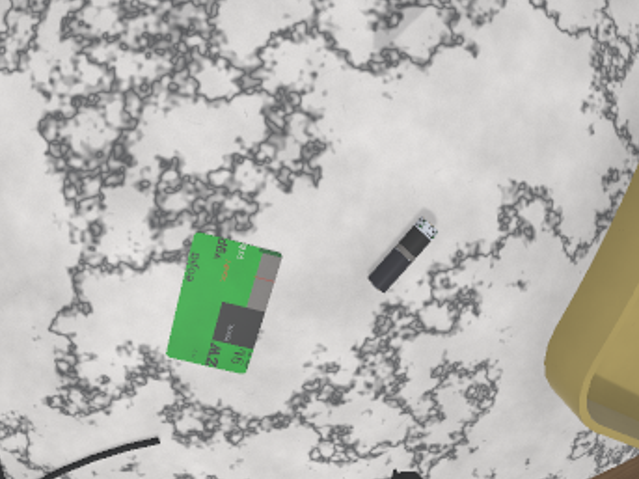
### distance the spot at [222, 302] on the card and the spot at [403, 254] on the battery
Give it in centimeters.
~11.3 centimetres

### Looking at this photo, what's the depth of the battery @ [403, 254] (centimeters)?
~29.8 centimetres

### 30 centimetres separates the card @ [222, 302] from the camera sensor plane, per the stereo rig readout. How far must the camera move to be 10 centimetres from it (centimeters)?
20 centimetres

